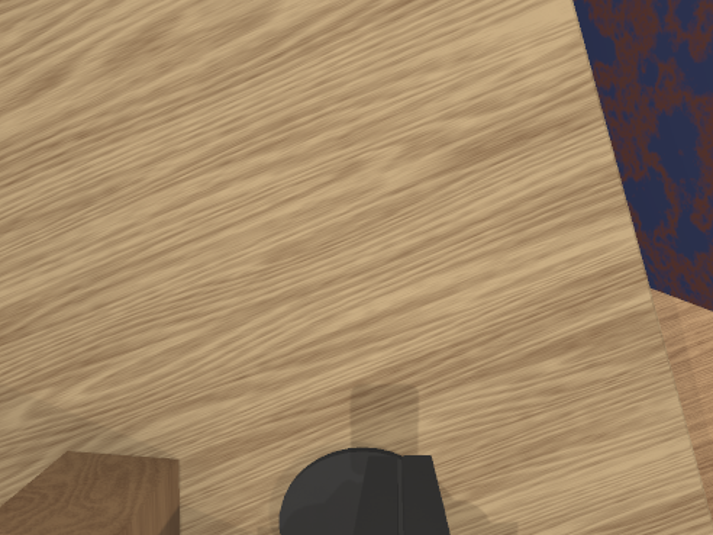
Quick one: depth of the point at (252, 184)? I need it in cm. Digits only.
21
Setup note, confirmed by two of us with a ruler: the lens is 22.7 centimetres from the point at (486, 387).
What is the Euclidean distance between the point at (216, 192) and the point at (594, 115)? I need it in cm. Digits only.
18.3
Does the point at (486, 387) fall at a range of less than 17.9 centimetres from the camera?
No
